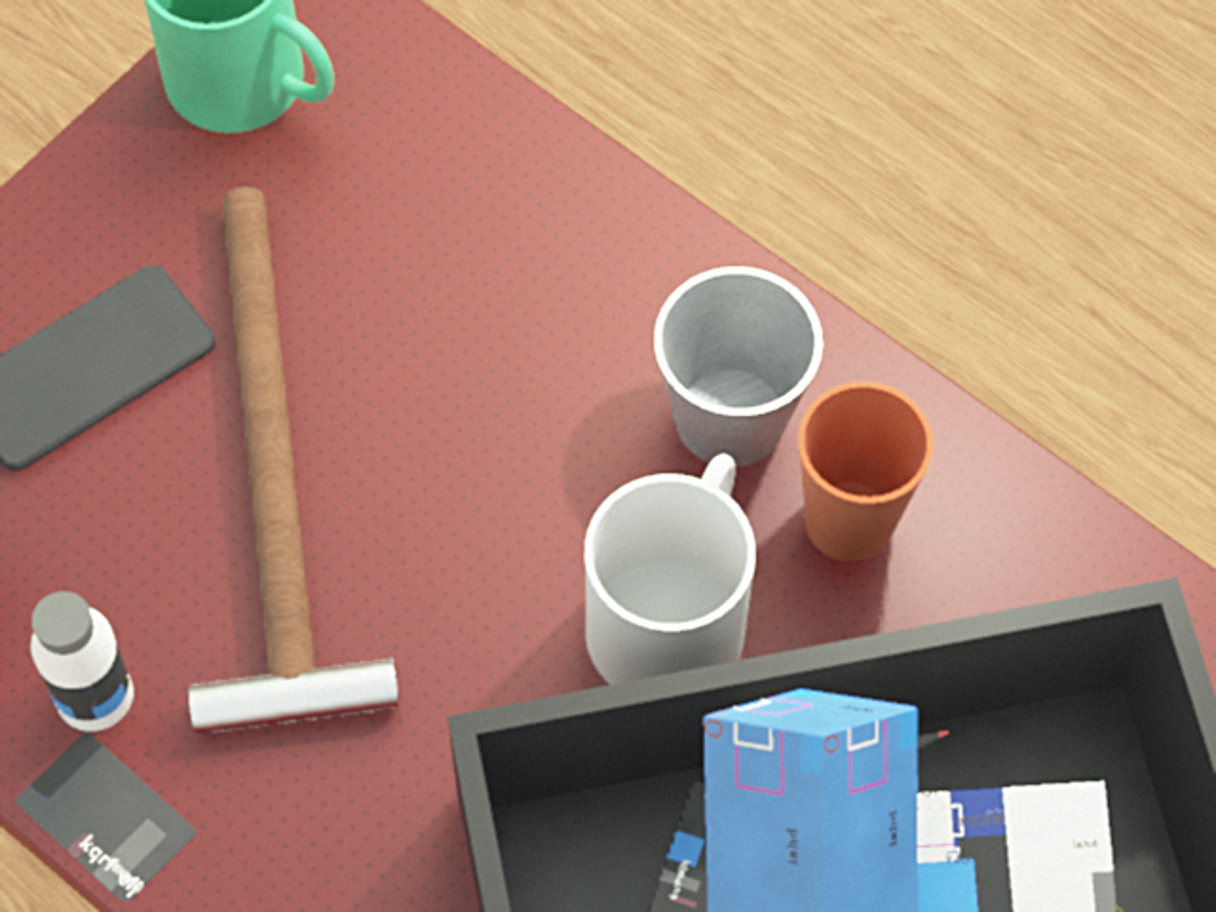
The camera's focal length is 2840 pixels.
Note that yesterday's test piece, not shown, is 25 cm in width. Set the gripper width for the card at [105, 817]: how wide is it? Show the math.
Distance ~ 152.0 cm
Opposite edges: (70, 854), (139, 780)
Size in the image = sqrt((139 - 70)**2 + (854 - 780)**2) = 101 px
True size = distance * size in the image / focal length = 152.0 * 101 / 2840 = 5.4 cm
